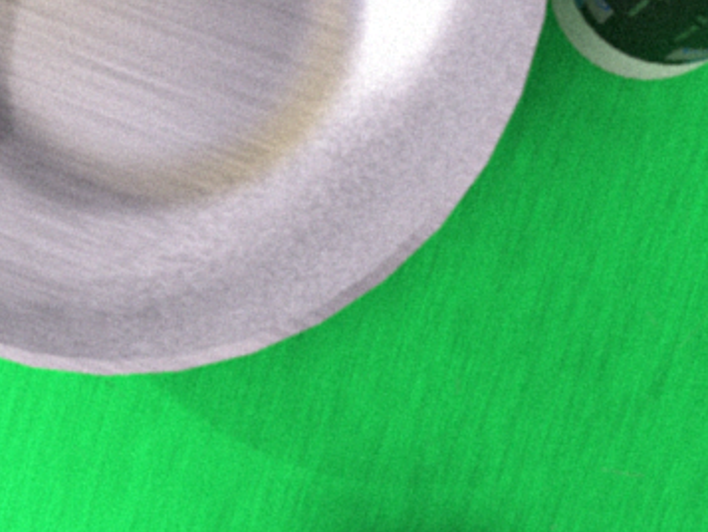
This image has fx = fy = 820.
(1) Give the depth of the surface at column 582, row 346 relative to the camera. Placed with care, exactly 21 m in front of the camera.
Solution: I think there's been a mix-up: it looks like 21.2 cm, not 21 m.
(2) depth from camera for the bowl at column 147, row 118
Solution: 20.6 cm.
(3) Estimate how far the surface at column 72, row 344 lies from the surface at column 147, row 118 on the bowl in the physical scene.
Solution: 6.3 cm.
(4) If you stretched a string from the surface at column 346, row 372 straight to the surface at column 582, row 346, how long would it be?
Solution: 6 cm.
